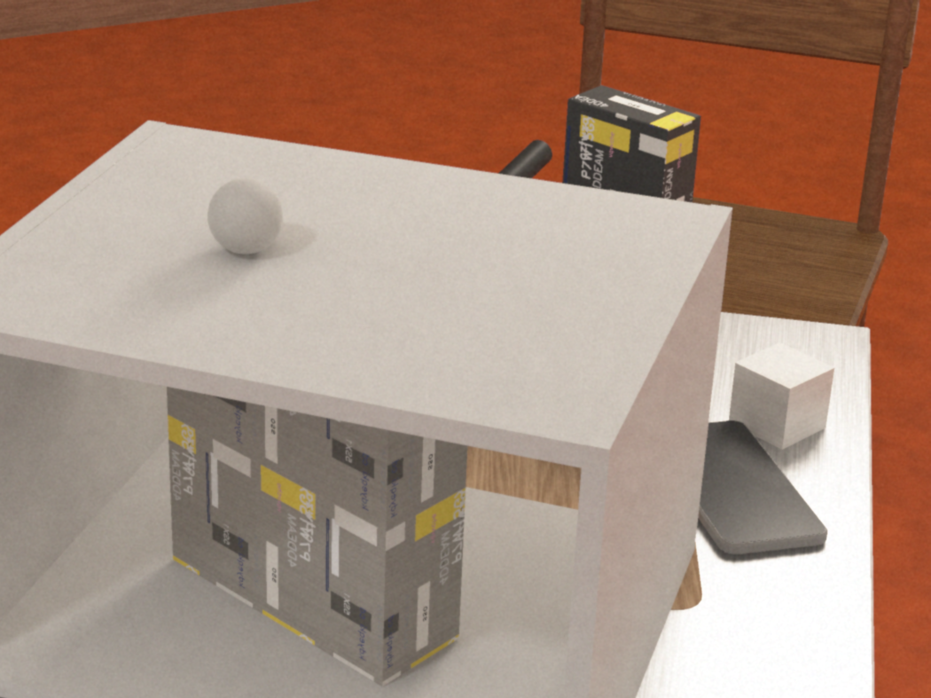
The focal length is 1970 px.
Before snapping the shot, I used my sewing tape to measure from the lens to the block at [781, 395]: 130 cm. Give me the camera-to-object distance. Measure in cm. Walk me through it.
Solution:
Distance from the camera = 130.0 cm (from the question)
No estimate is needed, so the answer is 130.0 cm.
